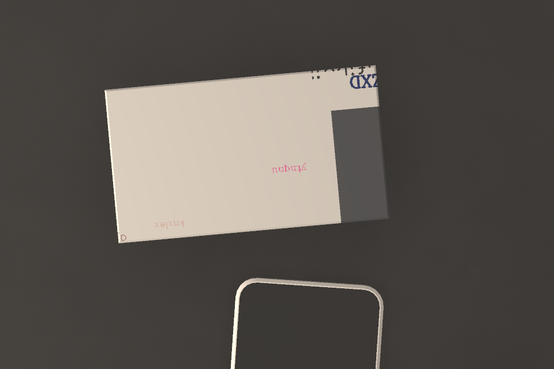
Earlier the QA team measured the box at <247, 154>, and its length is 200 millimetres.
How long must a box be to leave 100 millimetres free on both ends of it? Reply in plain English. It works out to 400 millimetres.
